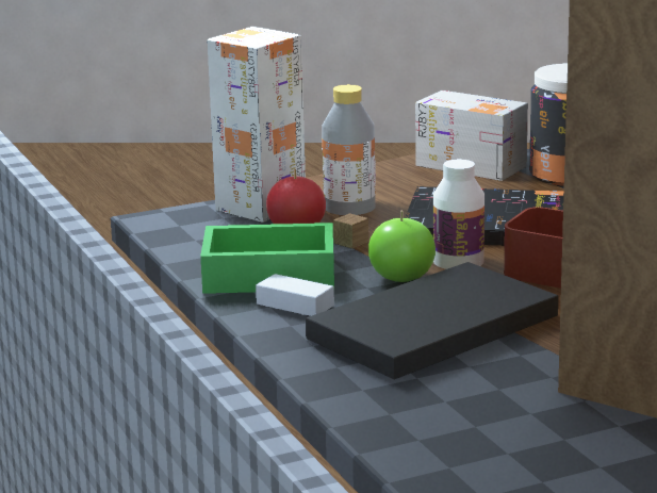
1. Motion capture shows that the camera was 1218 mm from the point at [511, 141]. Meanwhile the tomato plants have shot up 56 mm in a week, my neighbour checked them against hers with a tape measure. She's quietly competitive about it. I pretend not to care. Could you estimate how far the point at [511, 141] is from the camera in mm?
1218 mm.
